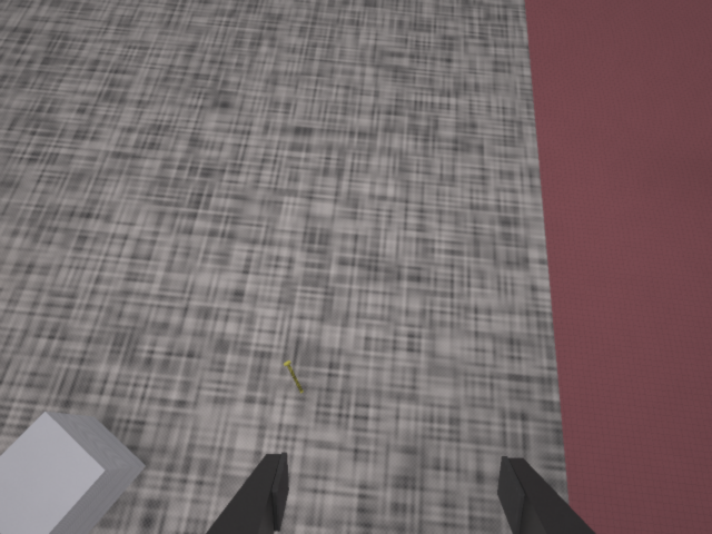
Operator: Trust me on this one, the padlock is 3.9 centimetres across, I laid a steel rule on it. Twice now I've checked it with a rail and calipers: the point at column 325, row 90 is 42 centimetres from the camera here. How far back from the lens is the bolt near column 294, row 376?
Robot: 30.6 centimetres.
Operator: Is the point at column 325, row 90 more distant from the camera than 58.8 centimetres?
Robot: No.
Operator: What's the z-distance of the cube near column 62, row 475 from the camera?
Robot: 23.3 centimetres.
